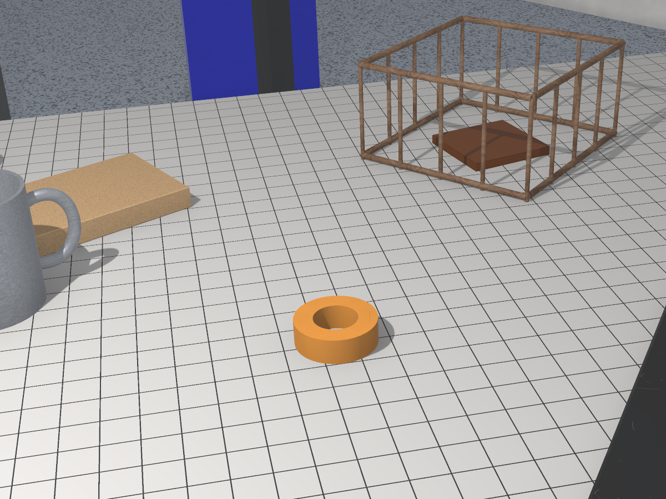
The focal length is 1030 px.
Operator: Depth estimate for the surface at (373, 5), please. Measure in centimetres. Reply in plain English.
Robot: Roughly 392.2 cm from the viewpoint.
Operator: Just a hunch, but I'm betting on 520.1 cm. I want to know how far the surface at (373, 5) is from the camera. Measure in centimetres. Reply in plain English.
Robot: About 392.2 cm.
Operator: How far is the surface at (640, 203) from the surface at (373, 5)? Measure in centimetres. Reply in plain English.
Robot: It's about 315.5 cm.
